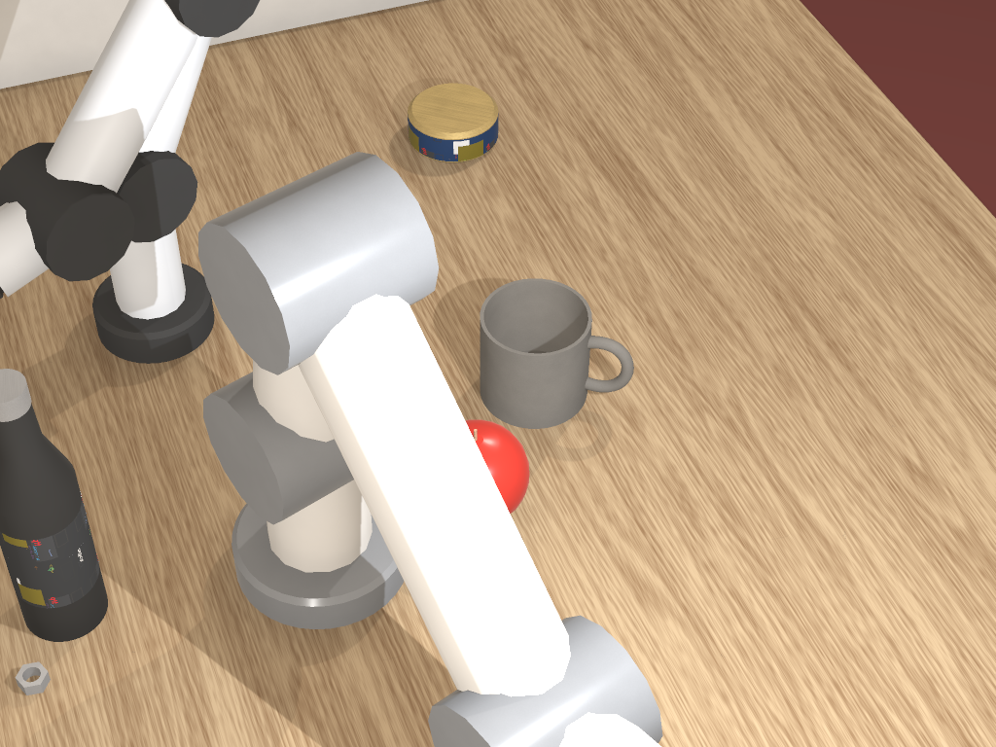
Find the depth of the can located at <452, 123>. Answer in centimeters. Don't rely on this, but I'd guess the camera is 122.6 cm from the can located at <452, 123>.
Maybe 157 cm.
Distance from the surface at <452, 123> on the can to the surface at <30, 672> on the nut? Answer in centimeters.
~65.2 cm
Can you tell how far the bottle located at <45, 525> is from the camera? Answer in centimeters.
Around 111.6 cm.
